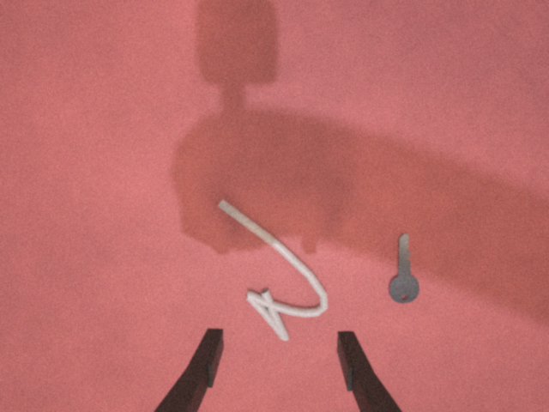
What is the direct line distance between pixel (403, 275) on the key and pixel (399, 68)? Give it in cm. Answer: 14
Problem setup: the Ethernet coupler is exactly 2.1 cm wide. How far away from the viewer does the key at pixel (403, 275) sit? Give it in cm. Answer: 22.9
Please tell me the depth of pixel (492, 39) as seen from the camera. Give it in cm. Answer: 20.6
